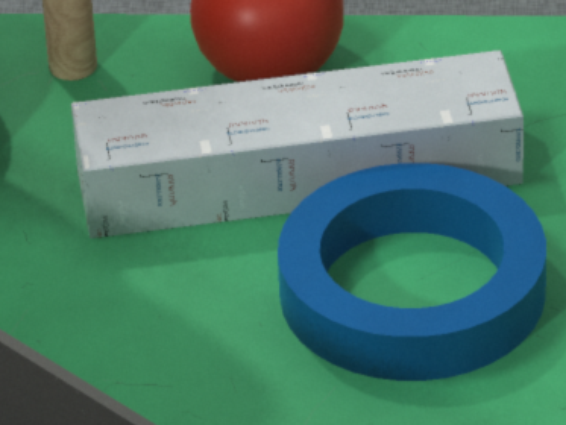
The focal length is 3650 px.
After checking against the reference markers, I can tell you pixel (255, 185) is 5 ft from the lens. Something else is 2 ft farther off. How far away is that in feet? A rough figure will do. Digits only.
7
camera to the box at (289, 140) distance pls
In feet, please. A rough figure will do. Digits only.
5
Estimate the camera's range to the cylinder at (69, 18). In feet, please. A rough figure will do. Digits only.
5
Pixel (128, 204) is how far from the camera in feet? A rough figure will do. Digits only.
5
